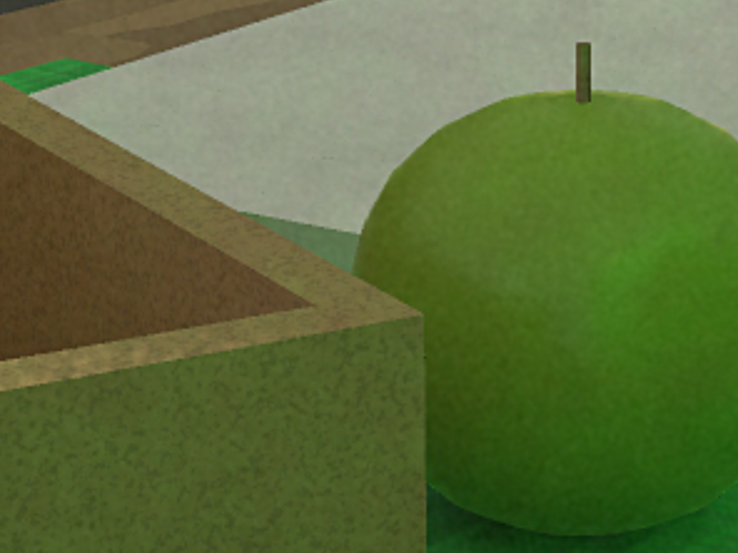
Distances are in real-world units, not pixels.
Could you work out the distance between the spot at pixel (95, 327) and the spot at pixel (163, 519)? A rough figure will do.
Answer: I'd say 0.09 m.
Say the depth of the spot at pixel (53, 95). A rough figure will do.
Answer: The camera is 0.82 m from the spot at pixel (53, 95).
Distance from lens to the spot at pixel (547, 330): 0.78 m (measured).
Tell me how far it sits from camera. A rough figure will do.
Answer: Using the given value, 0.78 m.
